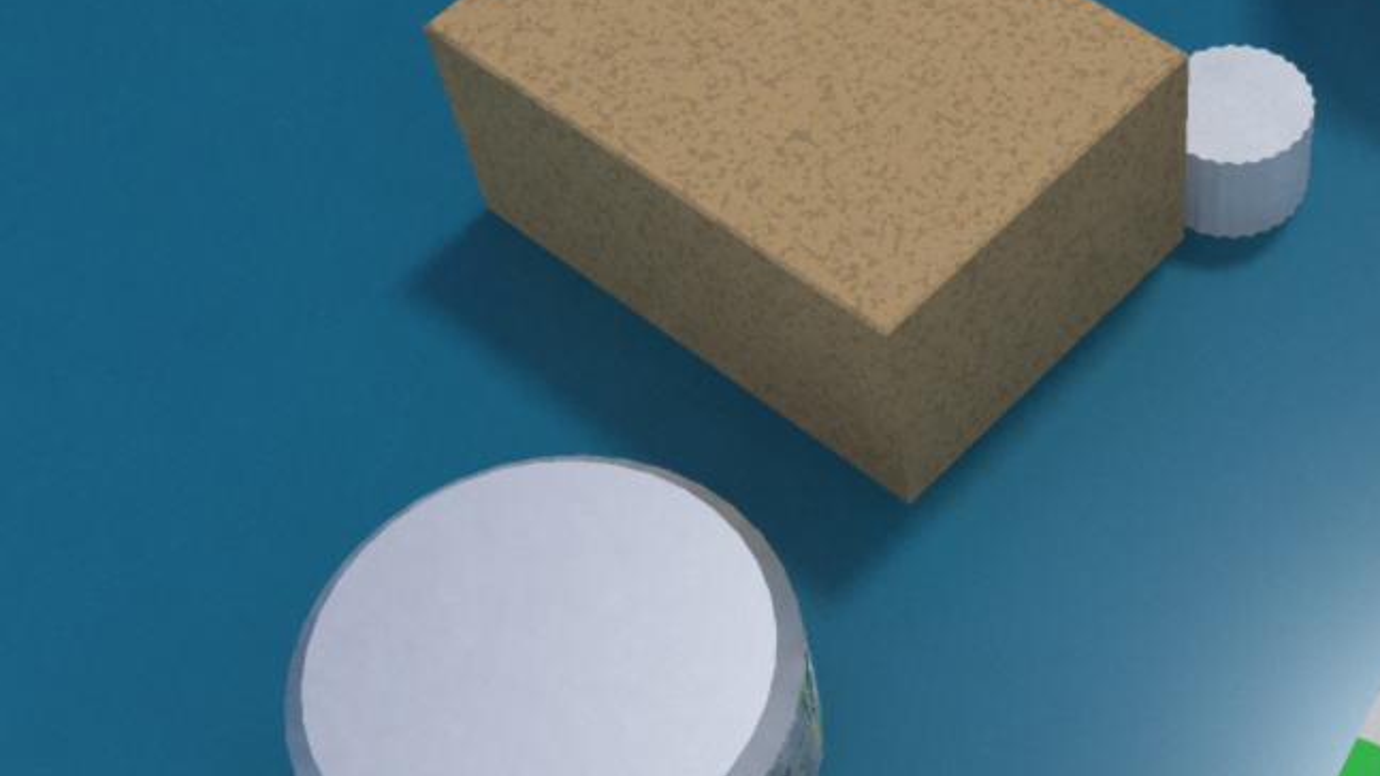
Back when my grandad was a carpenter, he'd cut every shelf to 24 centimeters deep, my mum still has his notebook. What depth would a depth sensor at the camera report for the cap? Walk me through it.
Physical size ~ 3.6 cm
Opposite edges: (1246, 236), (1252, 50)
Apparent size = sqrt((1252 - 1246)**2 + (236 - 50)**2) = 186 px
Focal length ~ 2330 px
Distance from the camera = focal length * physical size / apparent size = 2330 * 3.6 / 186 = 45.1 cm
